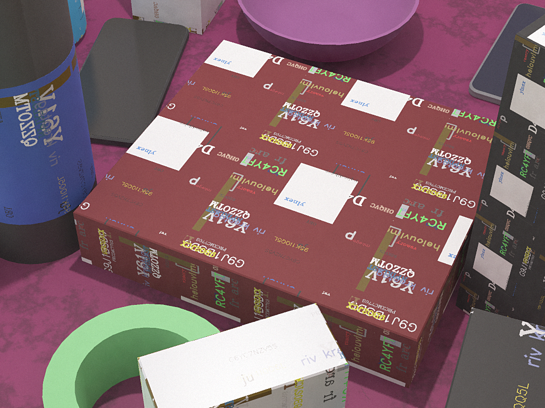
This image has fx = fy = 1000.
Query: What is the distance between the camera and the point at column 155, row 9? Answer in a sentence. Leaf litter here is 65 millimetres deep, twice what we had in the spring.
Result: The range from the camera to the point at column 155, row 9 is 883 millimetres.
